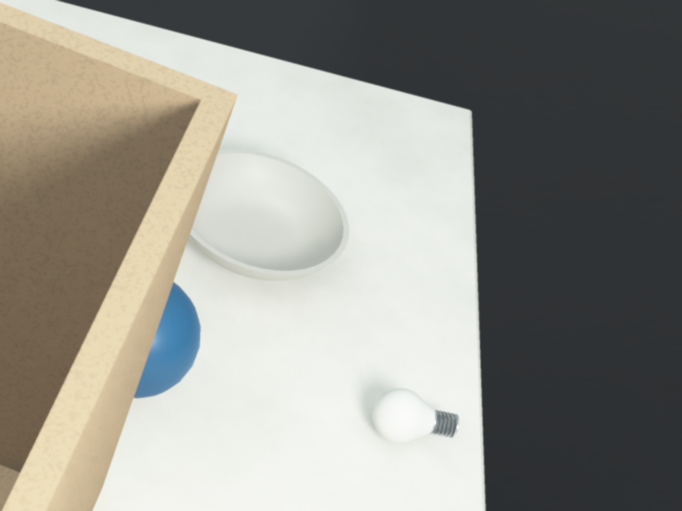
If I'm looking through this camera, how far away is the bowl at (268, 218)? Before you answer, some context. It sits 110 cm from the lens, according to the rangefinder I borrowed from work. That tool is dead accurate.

110 cm

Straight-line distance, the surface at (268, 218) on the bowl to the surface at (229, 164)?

3.5 cm

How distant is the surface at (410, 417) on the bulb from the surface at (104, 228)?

22.7 cm

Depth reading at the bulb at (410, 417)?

99.5 cm

